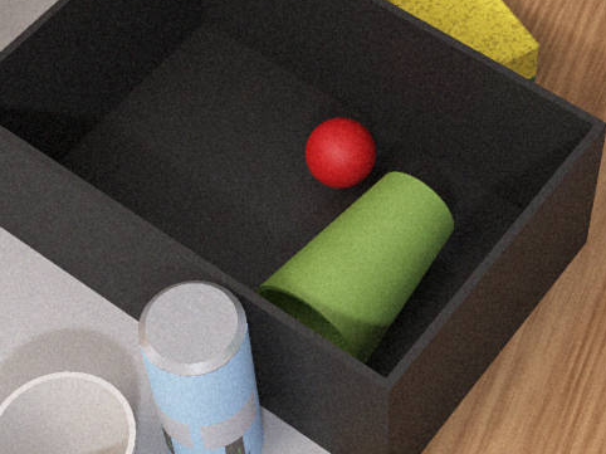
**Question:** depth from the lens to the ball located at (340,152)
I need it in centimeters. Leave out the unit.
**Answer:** 96.3

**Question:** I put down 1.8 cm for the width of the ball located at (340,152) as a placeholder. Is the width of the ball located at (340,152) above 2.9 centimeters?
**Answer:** Yes.

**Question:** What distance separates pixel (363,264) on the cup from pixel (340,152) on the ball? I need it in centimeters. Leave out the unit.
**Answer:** 10

